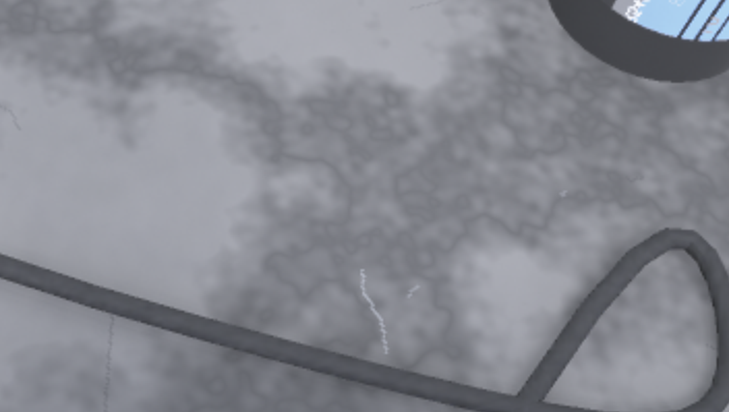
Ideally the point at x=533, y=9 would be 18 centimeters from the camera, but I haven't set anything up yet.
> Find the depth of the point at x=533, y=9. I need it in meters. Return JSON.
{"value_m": 0.263}
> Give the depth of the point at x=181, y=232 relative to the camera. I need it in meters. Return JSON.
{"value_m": 0.212}
